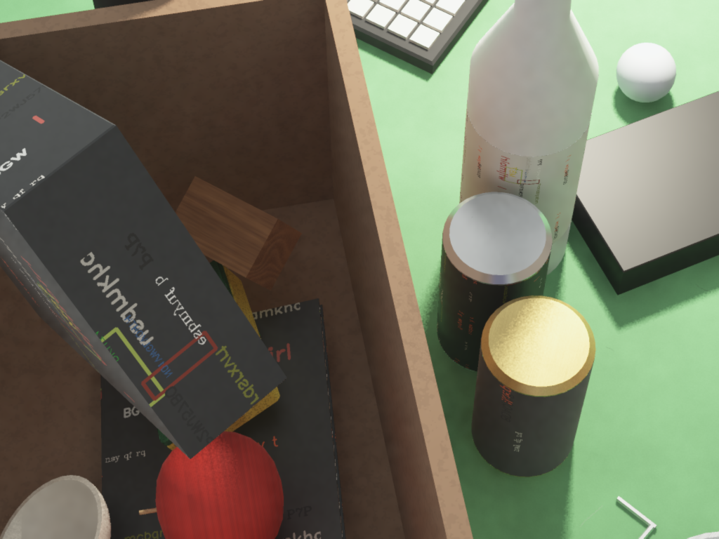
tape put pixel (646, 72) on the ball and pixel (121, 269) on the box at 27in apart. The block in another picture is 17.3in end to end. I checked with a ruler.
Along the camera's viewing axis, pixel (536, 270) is 48.7in out.
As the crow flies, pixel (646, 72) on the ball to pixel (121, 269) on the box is 27in.
